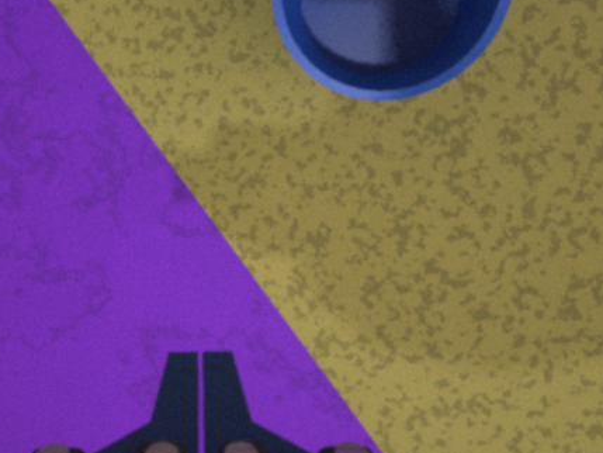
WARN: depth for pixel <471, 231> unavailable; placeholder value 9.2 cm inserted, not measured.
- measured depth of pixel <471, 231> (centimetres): 27.6
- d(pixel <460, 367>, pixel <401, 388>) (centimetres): 2.9
